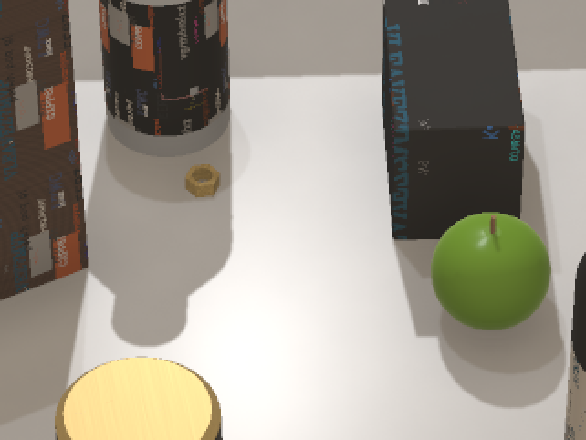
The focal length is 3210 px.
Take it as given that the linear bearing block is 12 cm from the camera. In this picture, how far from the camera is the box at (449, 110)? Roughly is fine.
162 cm

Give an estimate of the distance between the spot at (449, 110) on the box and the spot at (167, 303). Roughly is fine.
17 cm

